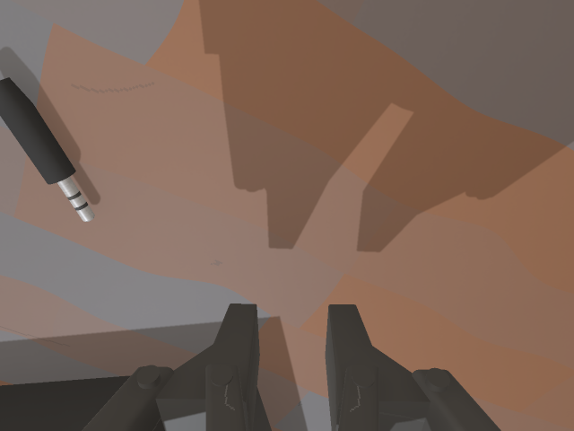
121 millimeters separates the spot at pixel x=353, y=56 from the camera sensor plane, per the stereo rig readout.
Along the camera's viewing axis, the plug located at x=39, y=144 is 131 millimeters out.
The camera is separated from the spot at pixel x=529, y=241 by 155 millimeters.
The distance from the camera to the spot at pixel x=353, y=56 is 121 millimeters.
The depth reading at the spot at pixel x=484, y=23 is 115 millimeters.
